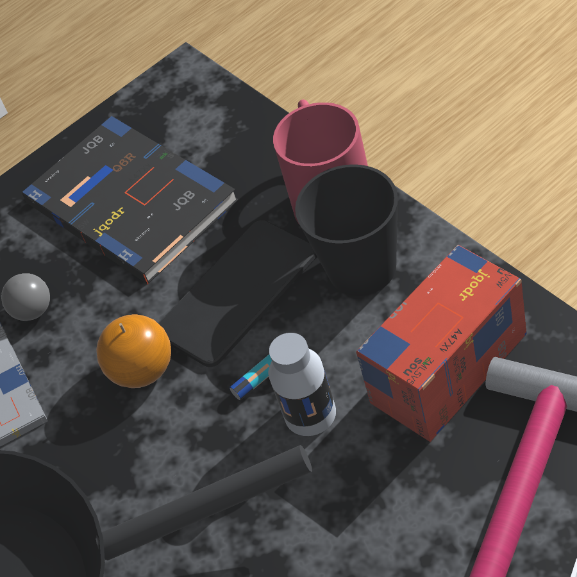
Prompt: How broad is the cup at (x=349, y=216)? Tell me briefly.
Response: The cup at (x=349, y=216): about 82 mm.

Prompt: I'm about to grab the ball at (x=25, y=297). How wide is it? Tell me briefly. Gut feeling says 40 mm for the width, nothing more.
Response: About 42 mm.

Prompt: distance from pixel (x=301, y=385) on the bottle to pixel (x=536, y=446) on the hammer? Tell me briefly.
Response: Approximately 187 mm.

